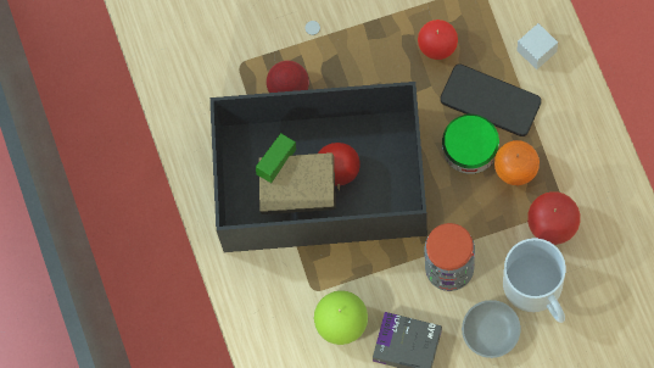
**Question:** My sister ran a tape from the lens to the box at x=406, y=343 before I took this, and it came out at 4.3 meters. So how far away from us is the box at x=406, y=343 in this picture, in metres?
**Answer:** 4.3 meters

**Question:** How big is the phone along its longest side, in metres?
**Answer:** 0.19 meters

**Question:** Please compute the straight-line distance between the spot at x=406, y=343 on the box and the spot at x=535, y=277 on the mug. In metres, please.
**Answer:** 0.28 meters

